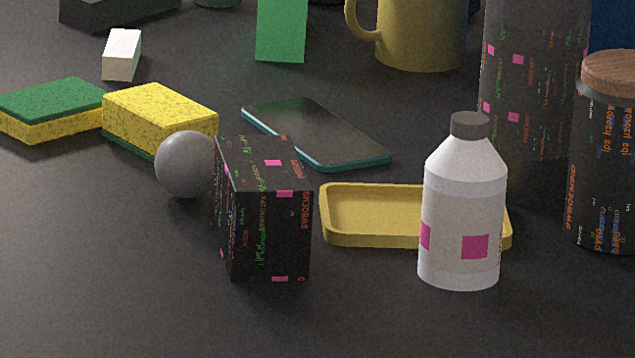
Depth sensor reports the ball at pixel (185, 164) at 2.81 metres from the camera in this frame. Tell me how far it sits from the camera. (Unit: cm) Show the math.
Depth = 281.0 cm (your figure)
There's nothing to calculate: the depth is 281.0 cm.
